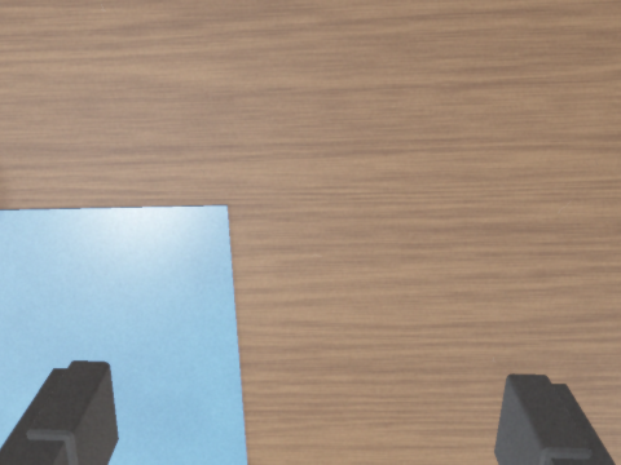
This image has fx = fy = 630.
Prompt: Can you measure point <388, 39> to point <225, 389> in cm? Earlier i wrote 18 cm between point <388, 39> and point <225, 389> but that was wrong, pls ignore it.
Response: 17.2

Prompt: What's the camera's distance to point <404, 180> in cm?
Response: 25.9

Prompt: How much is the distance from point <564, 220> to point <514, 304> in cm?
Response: 4.2

